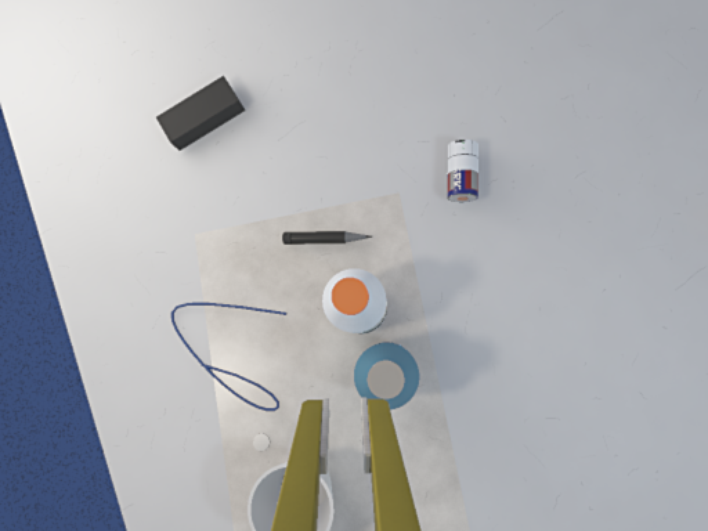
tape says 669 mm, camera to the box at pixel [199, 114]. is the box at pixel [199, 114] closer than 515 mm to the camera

No

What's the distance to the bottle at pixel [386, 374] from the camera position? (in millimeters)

468

